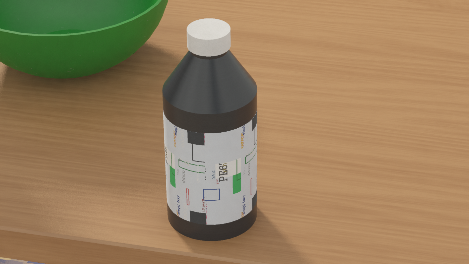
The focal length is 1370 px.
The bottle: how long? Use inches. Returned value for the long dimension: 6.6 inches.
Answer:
6.6 inches.
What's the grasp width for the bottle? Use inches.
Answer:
2.6 inches.
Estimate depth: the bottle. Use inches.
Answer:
38 inches.
